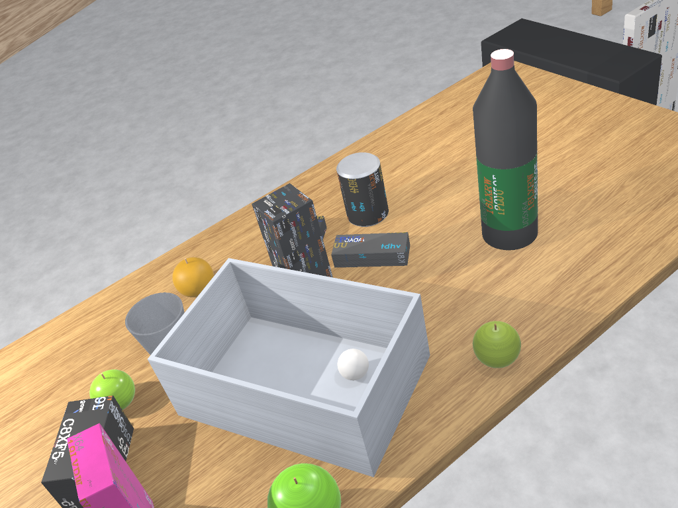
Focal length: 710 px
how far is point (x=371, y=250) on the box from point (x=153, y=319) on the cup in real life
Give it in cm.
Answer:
35.4
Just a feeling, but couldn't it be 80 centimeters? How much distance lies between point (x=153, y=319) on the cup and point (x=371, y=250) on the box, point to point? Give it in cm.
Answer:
35.4
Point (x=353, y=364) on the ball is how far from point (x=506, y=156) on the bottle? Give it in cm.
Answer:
36.4
